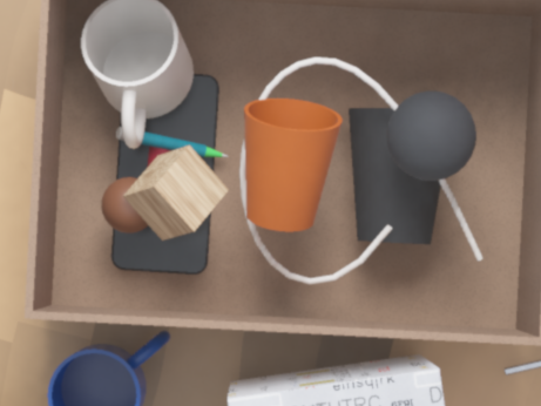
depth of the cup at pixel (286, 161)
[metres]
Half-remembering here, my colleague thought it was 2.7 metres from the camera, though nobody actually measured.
1.82 metres
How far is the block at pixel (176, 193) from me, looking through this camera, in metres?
1.86 metres
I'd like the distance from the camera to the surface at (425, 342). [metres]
1.98 metres
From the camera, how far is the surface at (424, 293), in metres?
1.97 metres
